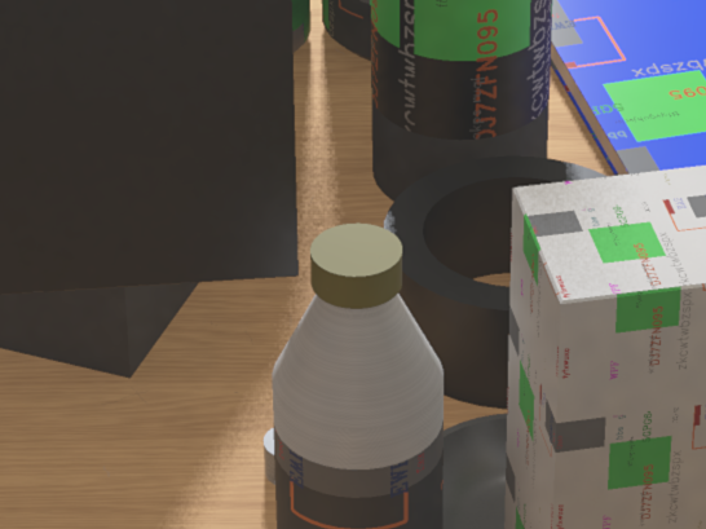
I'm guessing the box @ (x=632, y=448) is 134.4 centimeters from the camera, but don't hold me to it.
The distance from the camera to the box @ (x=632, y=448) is 100.3 centimeters.
